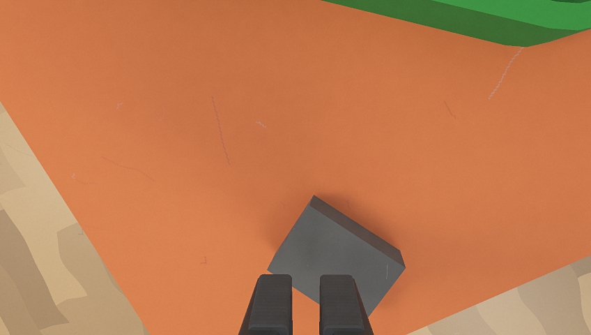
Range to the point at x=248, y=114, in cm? 16.8 centimeters
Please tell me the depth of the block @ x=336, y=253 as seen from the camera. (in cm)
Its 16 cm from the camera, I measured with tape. 16 centimeters
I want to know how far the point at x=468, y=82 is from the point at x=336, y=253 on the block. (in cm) 9.2 centimeters
